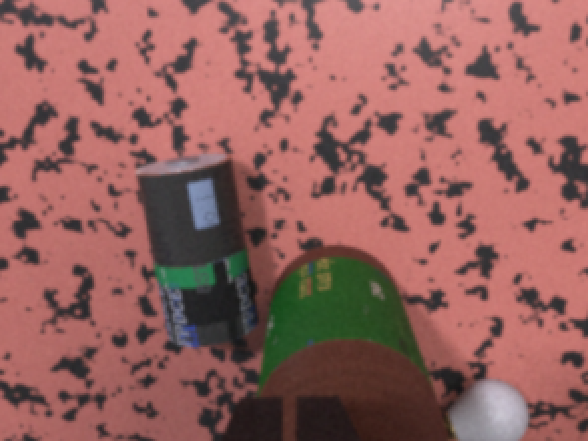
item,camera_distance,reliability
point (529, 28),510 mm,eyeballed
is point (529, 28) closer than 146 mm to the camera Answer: No.
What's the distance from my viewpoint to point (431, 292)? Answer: ~253 mm.
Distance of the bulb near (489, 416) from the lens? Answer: ~239 mm.
